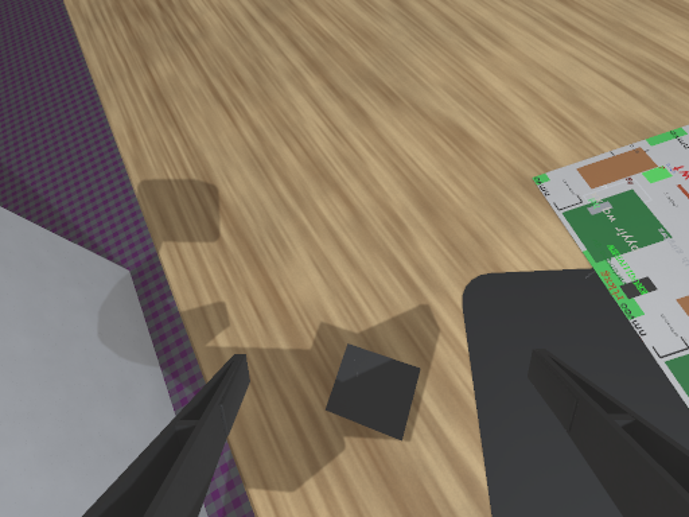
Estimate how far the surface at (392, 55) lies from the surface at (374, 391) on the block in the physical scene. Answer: 8.1 inches
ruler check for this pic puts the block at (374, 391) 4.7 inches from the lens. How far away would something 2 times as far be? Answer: 9.4 inches
